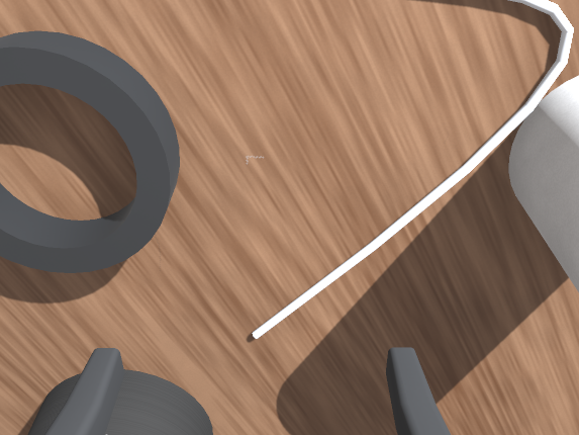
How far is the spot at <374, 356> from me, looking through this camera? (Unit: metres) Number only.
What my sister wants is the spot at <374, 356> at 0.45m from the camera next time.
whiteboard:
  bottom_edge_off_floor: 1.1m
0.33
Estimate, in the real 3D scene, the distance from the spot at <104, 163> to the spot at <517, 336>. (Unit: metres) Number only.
0.234
